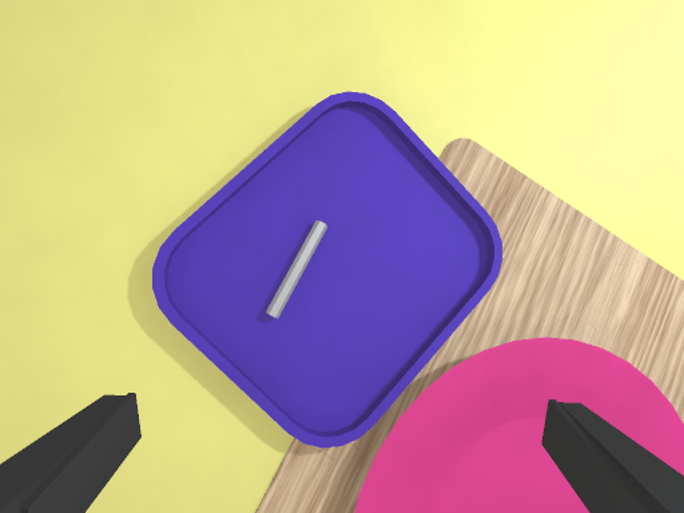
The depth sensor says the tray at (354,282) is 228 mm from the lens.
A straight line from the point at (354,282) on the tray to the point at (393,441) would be 93 mm long.
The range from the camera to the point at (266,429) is 216 mm.
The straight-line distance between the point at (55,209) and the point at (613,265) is 359 mm.
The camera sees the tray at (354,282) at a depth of 228 mm.
